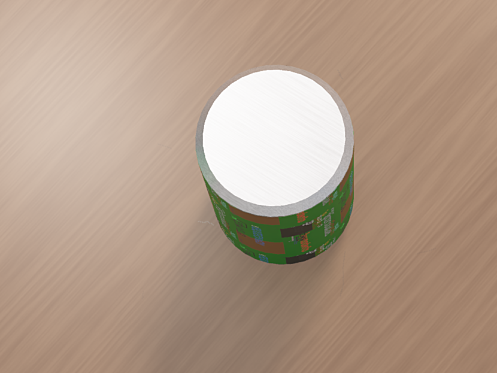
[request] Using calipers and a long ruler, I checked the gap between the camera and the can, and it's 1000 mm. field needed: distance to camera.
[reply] 1000 mm
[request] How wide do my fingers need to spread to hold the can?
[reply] 98 mm
